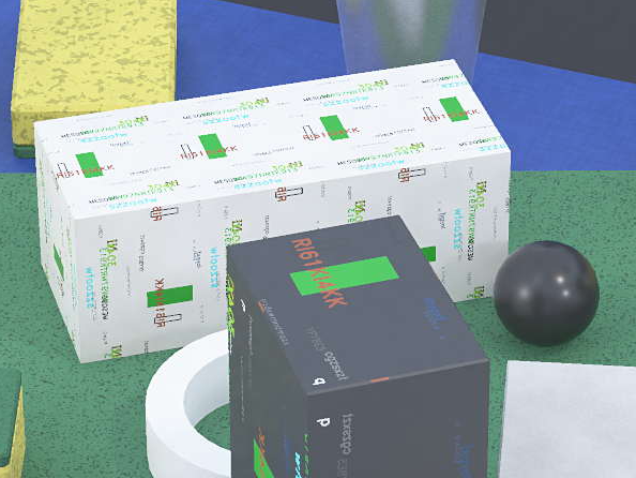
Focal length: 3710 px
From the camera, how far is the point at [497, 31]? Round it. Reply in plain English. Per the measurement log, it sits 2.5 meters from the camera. 2.5 meters.
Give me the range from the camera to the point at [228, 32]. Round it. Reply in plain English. Depth: 2.2 meters.
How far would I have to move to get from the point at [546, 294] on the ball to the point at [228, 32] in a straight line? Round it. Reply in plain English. It comes to 0.4 meters.
